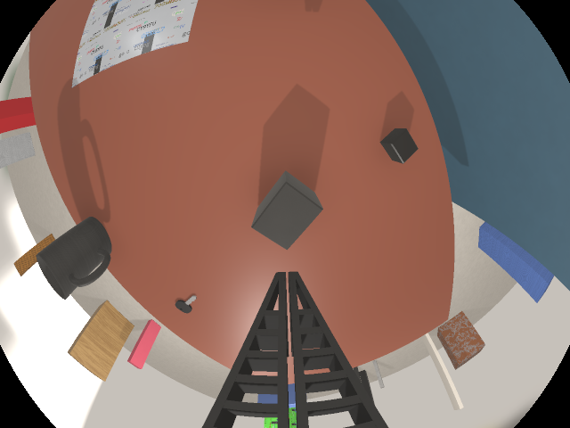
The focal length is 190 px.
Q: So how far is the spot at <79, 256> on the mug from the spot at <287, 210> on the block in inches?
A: 10
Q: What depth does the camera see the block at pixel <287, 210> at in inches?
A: 5
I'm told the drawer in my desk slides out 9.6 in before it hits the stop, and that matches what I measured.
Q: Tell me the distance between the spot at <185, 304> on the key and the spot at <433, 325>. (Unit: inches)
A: 20
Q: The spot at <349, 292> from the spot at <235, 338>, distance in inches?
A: 8
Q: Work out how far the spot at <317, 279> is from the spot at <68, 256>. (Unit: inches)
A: 12
